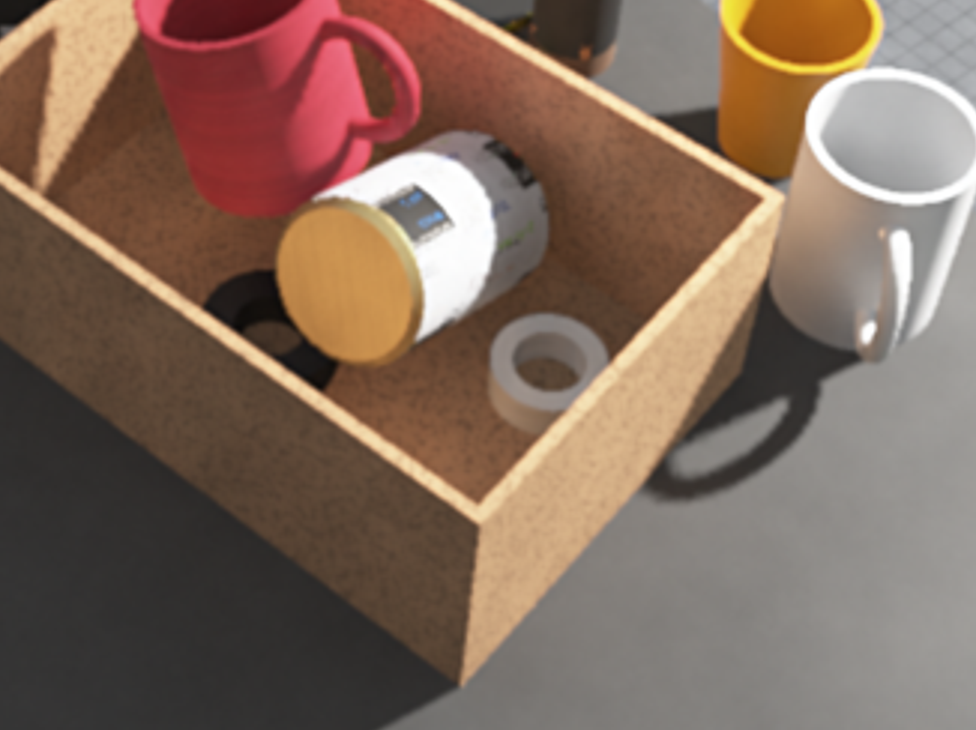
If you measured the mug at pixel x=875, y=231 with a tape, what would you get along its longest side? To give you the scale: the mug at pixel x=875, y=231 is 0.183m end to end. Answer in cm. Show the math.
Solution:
Physical size = 18.3 cm (given)
So the length is 18.3 cm.
